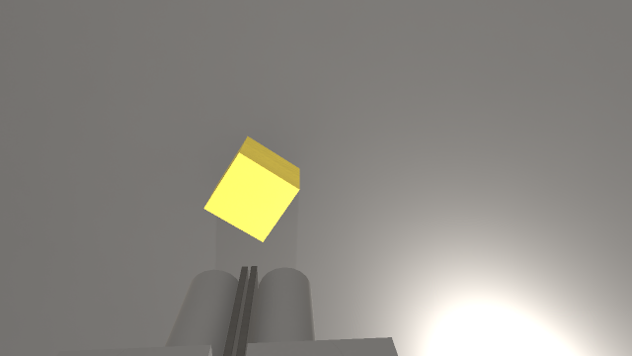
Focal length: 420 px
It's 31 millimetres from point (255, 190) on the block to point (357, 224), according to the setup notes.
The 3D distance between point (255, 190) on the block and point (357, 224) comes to 31 millimetres.
